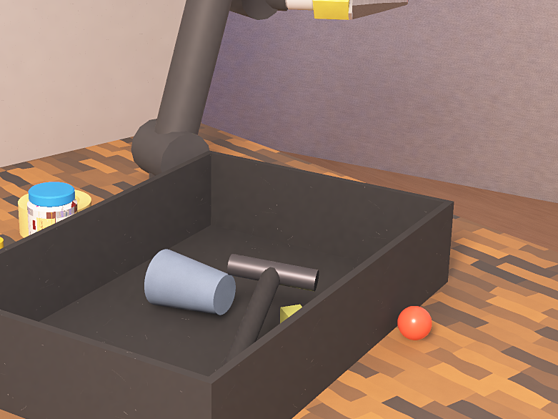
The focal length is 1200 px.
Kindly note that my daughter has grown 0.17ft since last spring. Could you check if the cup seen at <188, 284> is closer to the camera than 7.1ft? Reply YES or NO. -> YES
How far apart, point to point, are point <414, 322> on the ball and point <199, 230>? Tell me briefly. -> Around 1.5ft.
